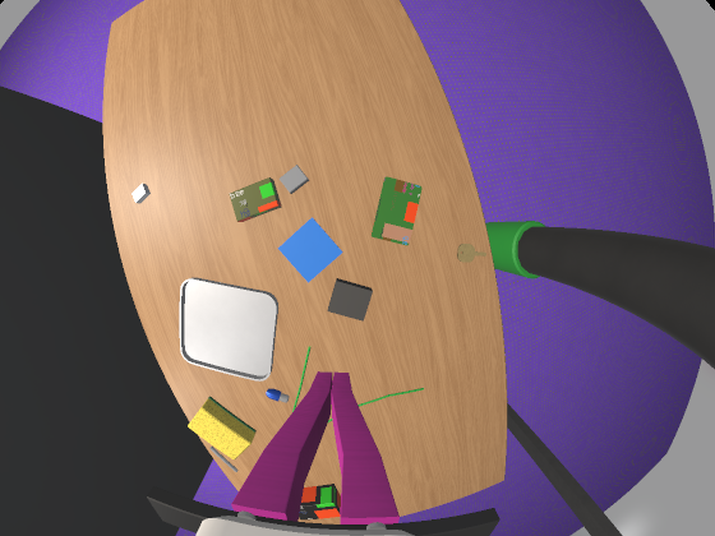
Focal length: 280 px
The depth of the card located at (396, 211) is 37 centimeters.
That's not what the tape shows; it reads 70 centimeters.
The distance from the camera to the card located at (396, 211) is 70 centimeters.
